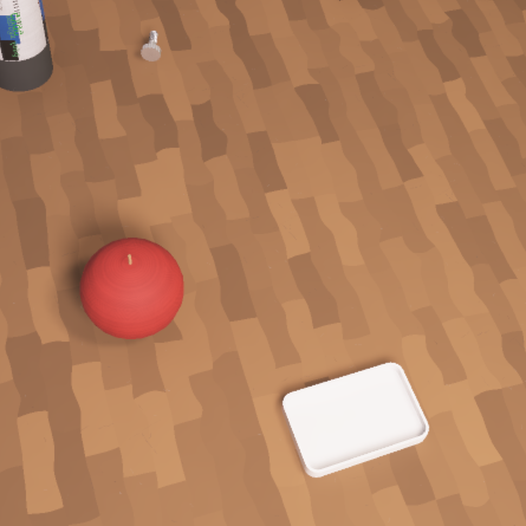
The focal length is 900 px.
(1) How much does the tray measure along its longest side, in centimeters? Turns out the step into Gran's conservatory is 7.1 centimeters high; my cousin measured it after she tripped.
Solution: 10.3 centimeters
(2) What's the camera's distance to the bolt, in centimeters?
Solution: 88.2 centimeters
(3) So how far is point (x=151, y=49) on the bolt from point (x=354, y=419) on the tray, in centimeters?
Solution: 41.8 centimeters
